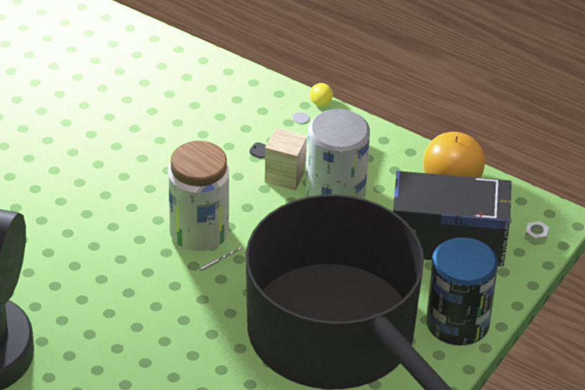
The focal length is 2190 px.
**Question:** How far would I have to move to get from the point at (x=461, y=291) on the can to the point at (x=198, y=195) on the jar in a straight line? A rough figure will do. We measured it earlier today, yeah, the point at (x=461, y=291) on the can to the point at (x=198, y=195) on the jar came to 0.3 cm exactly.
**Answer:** 0.3 cm can't be right. It looks like about 0.3 meters.

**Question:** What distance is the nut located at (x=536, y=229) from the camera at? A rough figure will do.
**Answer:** 2.6 meters or so.

